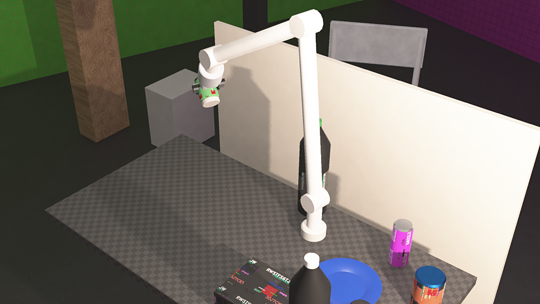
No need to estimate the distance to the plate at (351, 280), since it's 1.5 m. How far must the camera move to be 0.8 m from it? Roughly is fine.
0.7 m

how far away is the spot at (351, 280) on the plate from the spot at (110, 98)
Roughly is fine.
2 m

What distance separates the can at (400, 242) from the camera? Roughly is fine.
1.5 m

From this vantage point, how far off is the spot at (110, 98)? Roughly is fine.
3.2 m

